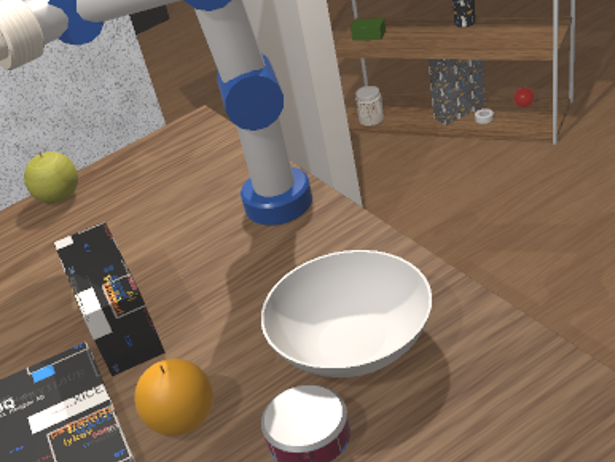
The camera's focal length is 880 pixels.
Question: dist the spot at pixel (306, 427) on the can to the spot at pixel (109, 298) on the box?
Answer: Around 26.8 centimeters.

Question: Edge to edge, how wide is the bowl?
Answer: 17.8 centimeters

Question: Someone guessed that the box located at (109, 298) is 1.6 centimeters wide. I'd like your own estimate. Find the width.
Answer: 6.3 centimeters wide.

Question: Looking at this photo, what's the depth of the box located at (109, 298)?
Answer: The box located at (109, 298) sits about 95.1 centimeters away.

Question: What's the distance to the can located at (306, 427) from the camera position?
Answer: The can located at (306, 427) sits about 84.1 centimeters away.

